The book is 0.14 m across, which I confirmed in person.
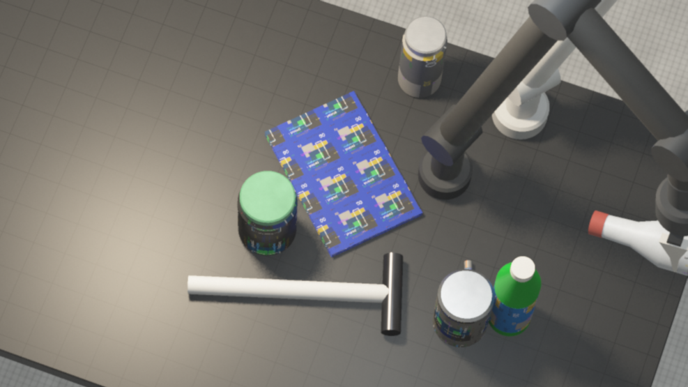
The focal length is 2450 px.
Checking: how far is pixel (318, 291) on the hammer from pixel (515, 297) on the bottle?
0.28 m
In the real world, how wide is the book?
0.14 m
